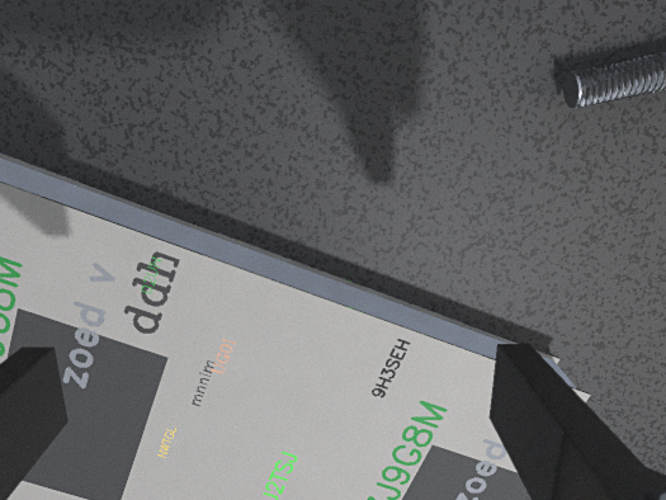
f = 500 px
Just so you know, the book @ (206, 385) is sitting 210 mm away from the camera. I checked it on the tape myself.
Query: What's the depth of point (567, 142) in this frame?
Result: 211 mm
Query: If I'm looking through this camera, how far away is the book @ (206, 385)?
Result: 210 mm
